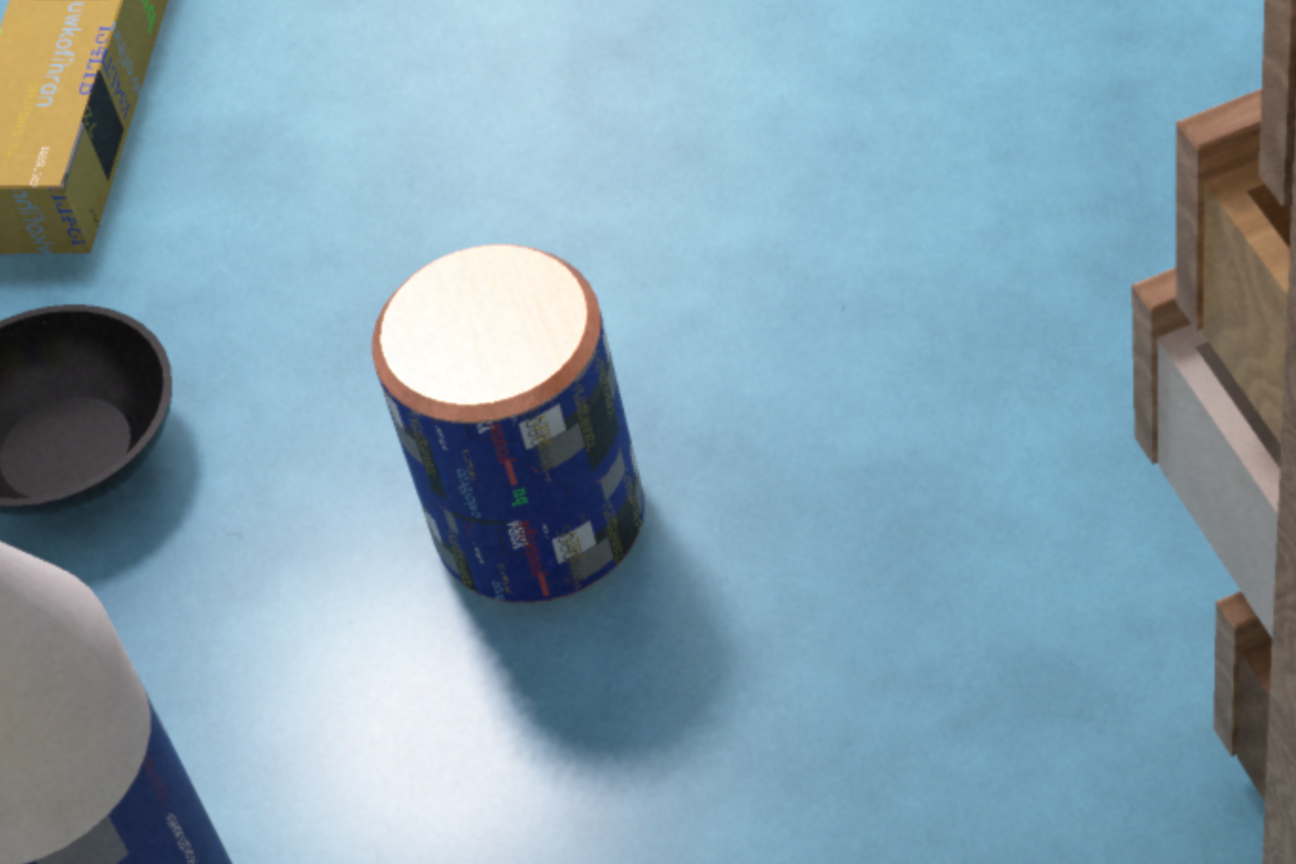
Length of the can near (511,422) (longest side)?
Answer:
126 millimetres
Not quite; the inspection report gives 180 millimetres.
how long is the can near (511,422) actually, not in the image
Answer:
180 millimetres
